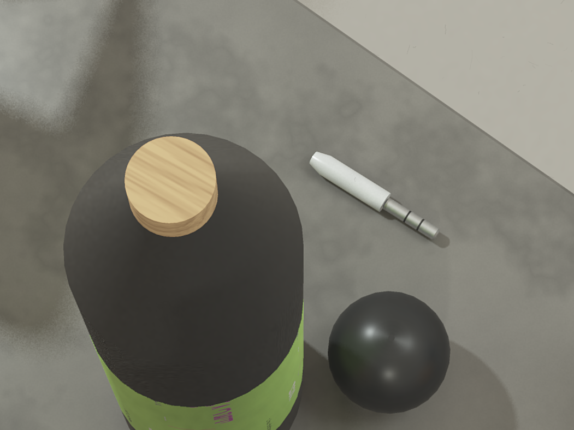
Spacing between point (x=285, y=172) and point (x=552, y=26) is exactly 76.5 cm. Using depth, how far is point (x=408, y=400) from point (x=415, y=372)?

It comes to 1.4 cm.

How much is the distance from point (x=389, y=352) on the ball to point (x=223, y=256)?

Straight line: 20.9 cm.

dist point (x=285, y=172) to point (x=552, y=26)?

It's 76.5 cm.

